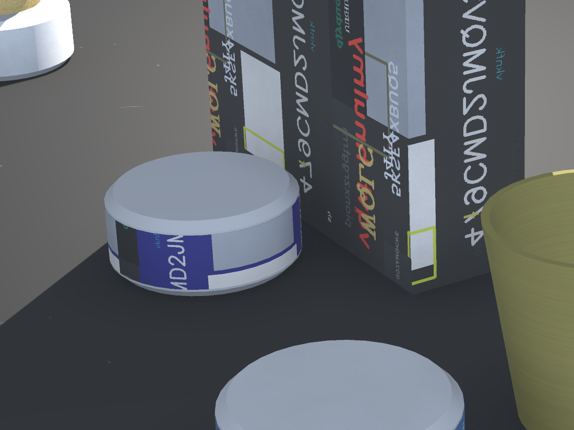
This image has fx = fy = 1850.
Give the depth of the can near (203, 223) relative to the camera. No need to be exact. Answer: 77 cm.
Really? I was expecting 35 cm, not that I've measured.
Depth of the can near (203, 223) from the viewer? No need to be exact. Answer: 77 cm.
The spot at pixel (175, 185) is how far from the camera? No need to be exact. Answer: 81 cm.
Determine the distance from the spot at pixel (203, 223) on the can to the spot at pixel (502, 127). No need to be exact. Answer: 13 cm.
